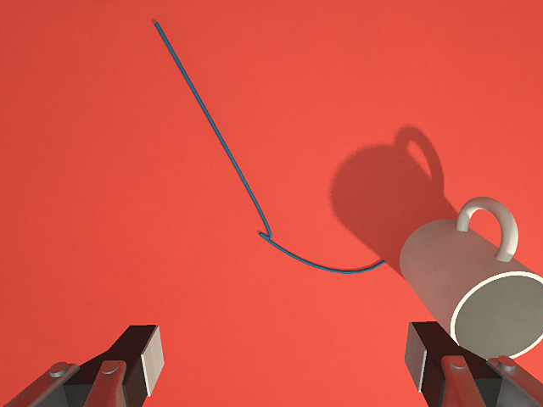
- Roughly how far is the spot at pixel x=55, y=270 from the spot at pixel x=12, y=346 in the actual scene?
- 0.098 meters
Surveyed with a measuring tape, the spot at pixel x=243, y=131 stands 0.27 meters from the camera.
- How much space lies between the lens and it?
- 0.27 meters
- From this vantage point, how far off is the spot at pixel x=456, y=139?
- 0.276 meters
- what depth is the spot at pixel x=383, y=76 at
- 0.259 meters
